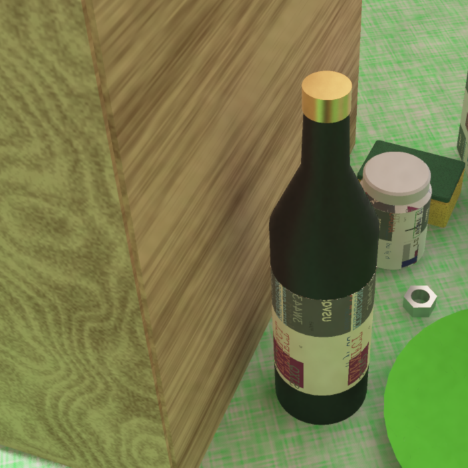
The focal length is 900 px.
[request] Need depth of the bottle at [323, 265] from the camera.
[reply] roughly 593 mm
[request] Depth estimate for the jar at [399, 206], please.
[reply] roughly 785 mm
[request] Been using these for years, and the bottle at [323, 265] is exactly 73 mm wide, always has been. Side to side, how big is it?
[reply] 73 mm
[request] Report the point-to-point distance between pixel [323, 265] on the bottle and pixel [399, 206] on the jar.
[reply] roughly 208 mm
